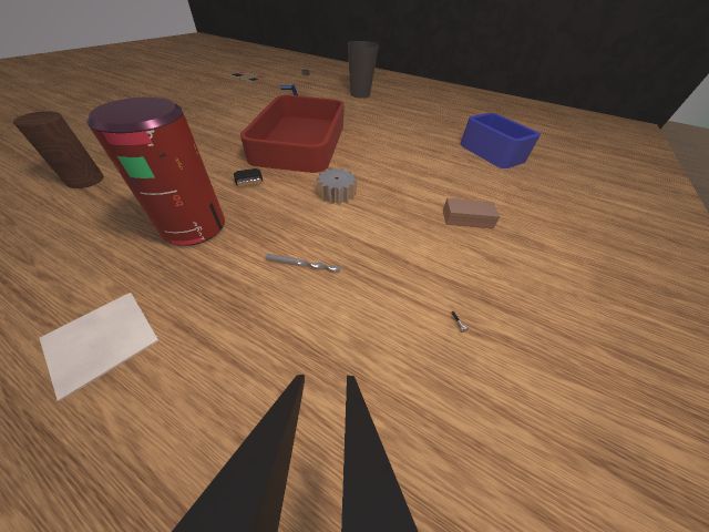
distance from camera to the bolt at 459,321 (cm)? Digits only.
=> 23.3
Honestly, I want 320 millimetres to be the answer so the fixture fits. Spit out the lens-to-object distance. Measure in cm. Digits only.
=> 23.3
